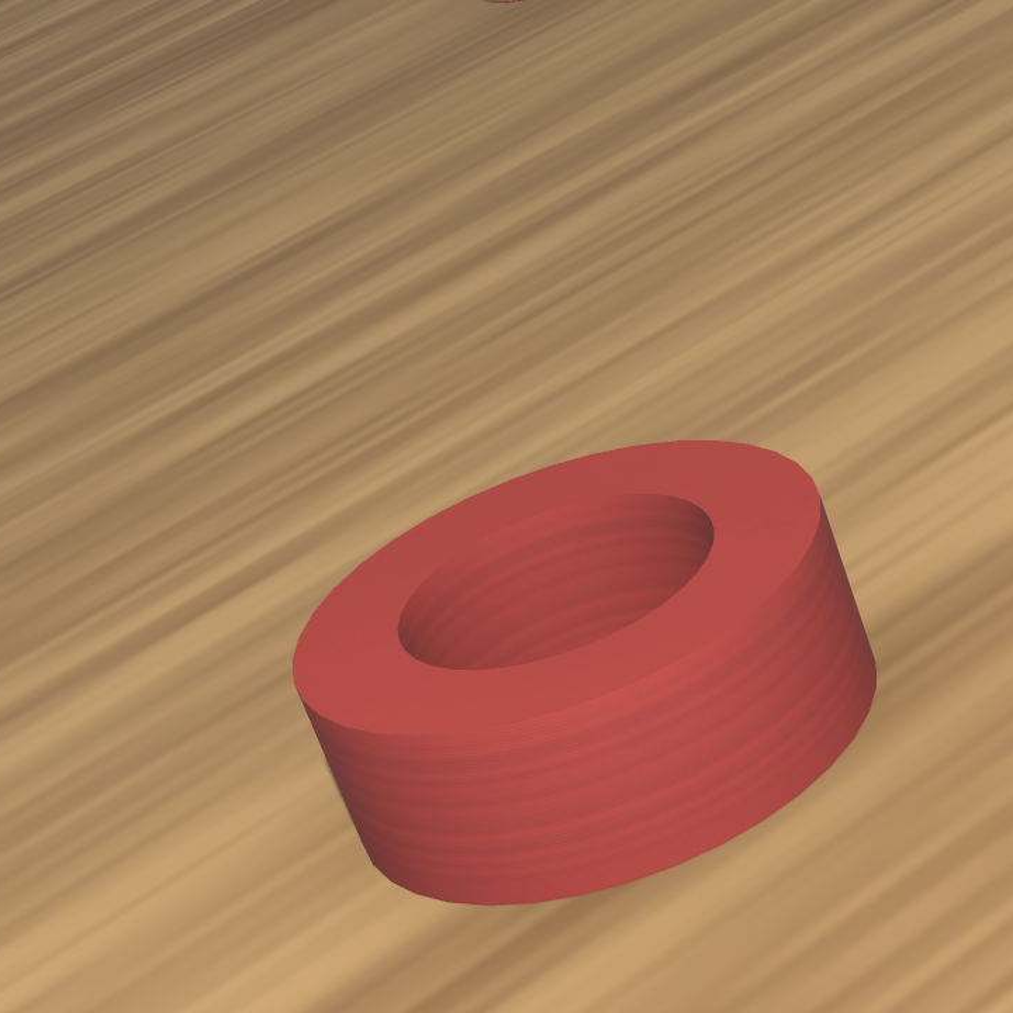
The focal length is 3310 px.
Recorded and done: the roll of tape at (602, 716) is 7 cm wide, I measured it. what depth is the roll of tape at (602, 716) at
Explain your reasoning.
Real span = 7.0 cm (as stated)
Edges: (329, 767), (847, 582)
Span in the image = √((847 − 329)² + (767 − 582)²) = 550 px
Distance from the camera = focal length × real span ÷ span in the image = 3310 × 7.0 ÷ 550 = 42.1 cm
